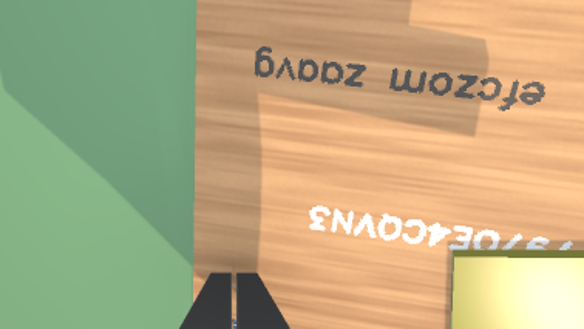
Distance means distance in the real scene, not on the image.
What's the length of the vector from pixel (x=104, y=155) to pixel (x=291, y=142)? 4 centimeters
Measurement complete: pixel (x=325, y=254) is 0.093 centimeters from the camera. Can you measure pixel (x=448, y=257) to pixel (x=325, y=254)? 3 centimeters
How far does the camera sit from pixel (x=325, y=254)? 0.093 centimeters can't be right. It looks like about 13 centimeters.
